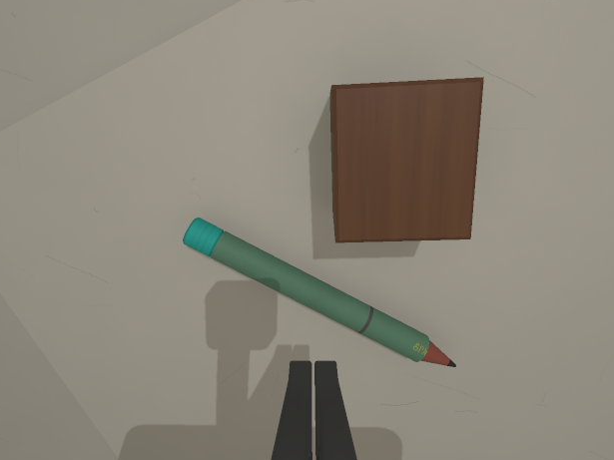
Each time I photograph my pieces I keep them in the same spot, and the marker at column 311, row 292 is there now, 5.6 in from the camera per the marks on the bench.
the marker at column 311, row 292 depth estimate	5.6 in
